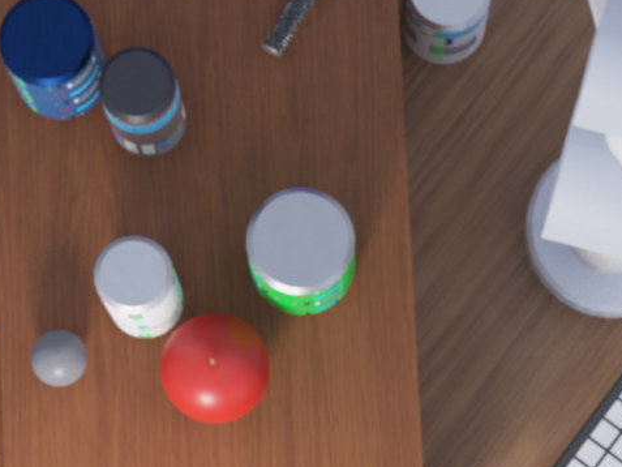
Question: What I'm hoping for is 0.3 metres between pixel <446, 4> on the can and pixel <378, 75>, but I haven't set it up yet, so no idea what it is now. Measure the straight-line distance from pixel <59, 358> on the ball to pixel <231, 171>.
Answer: About 0.19 metres.

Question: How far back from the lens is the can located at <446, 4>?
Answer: About 2.25 metres.

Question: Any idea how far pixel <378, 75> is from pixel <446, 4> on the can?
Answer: About 0.12 metres.

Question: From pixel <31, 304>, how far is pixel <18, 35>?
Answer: About 0.21 metres.

